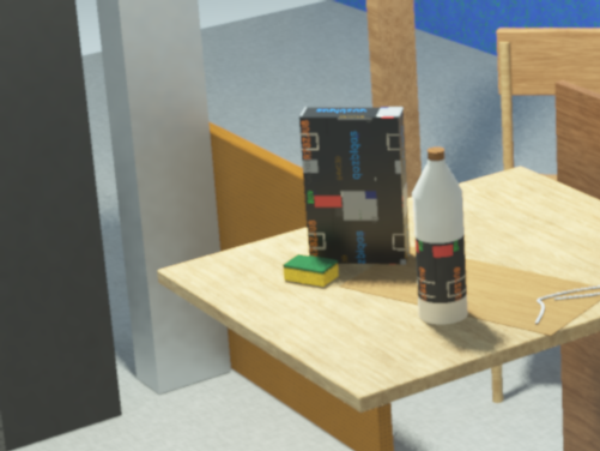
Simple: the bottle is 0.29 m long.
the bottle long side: 0.29 m
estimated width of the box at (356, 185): 0.18 m
